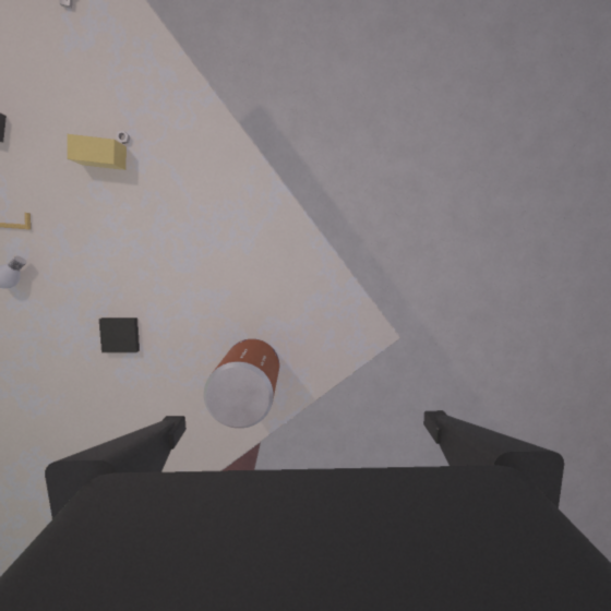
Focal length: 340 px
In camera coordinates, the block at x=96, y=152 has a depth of 39.4 centimetres.
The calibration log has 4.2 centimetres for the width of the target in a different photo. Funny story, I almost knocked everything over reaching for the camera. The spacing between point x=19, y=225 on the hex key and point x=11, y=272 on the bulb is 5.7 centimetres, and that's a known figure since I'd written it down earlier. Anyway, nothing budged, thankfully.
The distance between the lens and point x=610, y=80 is 99 centimetres.
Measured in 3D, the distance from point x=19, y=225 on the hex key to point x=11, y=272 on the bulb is 5.7 centimetres.
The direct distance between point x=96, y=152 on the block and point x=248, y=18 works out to 87.6 centimetres.
